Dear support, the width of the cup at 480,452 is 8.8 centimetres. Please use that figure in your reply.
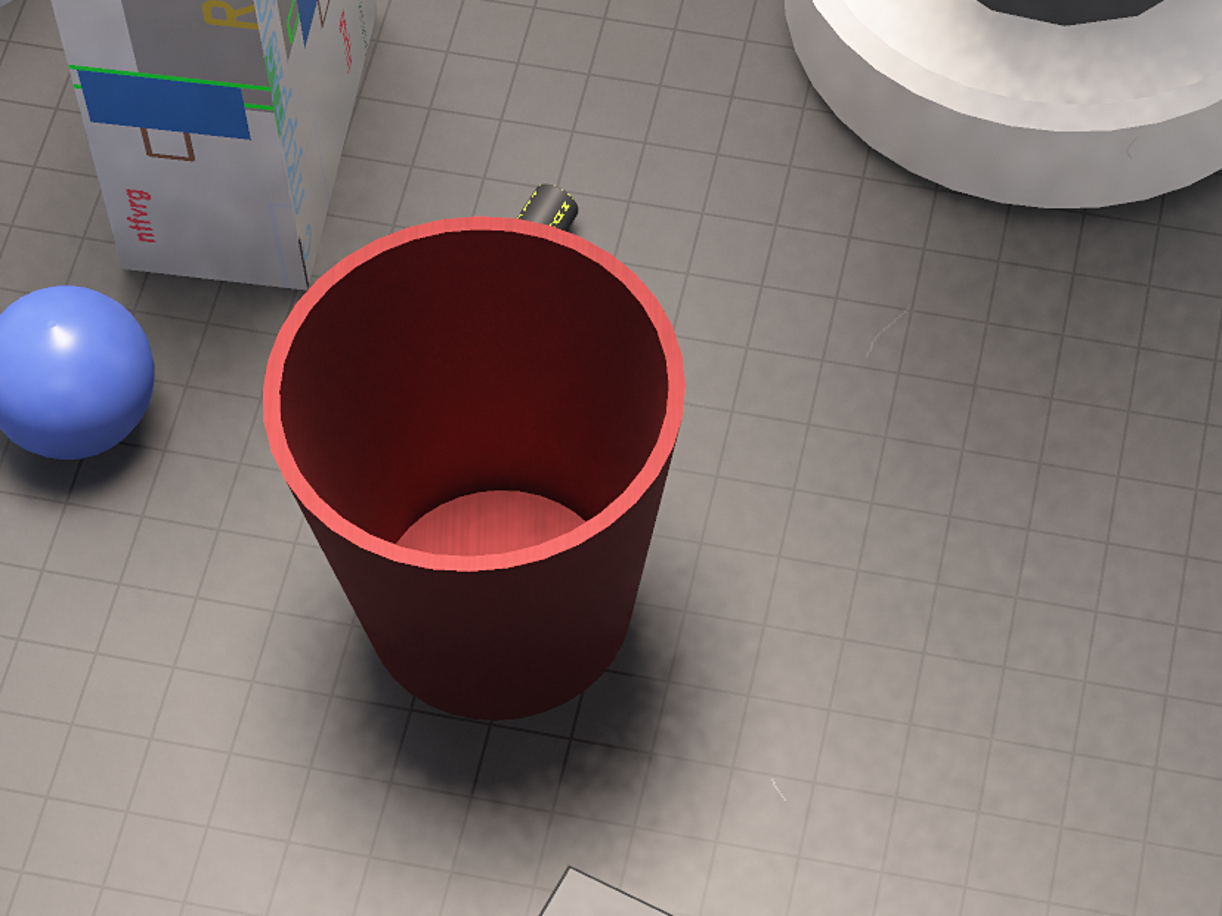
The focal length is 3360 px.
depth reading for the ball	80.3 centimetres
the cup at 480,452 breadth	8.8 centimetres
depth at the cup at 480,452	81.3 centimetres
